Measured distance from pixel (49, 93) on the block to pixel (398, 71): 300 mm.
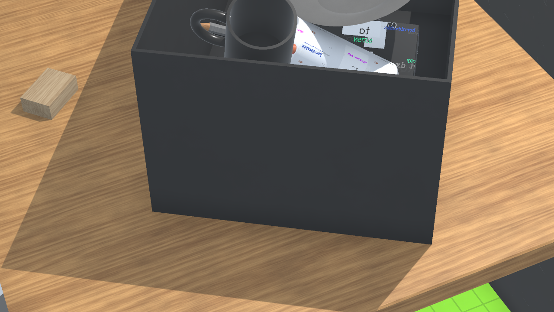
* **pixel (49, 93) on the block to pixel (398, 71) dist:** 300 mm.
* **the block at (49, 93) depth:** 961 mm.
